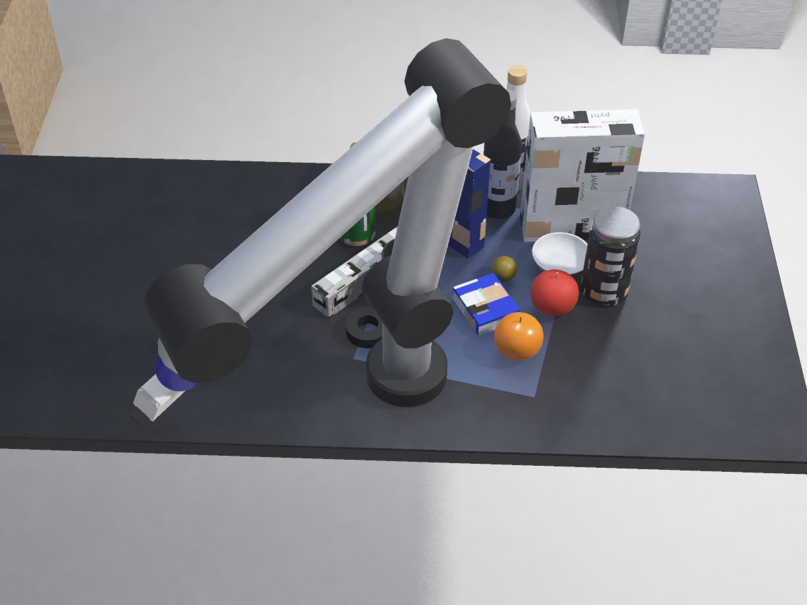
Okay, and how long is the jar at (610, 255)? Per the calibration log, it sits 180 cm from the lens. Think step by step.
Depth ≈ 180.0 cm (given)
Opposite edges: (600, 305), (619, 207)
Apparent size = √((619 - 600)² + (305 - 207)²) = 100 px
Focal length ≈ 1210 px
Actual size = depth · apparent size / focal length = 180.0 · 100 / 1210 = 14.9 cm
